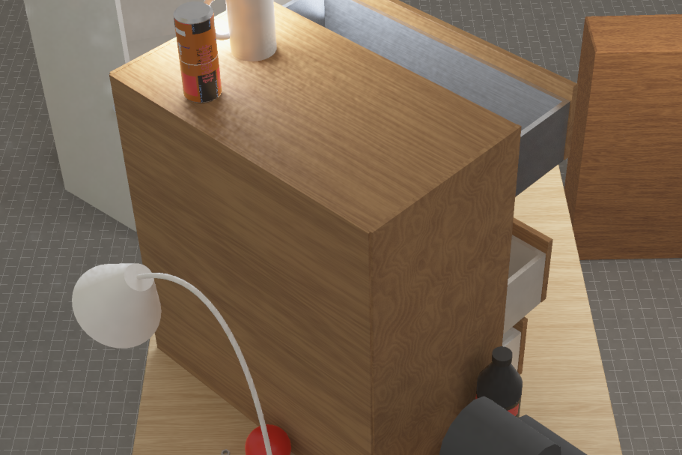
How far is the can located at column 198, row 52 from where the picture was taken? 1.65 m
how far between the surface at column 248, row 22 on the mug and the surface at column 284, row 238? 0.32 m
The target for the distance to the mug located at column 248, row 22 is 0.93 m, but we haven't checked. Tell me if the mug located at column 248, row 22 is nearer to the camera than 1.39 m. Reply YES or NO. NO
